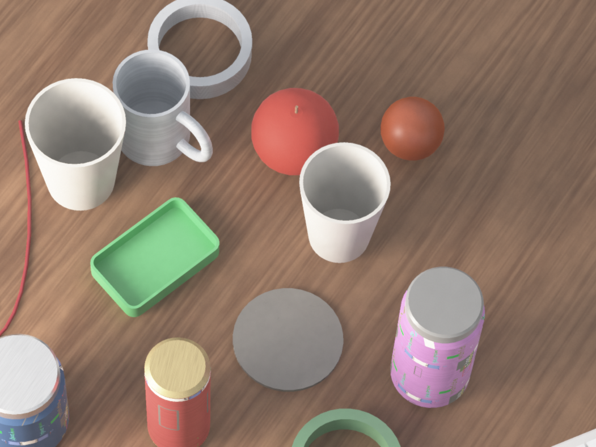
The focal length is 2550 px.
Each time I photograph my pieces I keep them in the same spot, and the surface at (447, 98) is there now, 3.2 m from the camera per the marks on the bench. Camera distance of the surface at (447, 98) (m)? 3.2 m
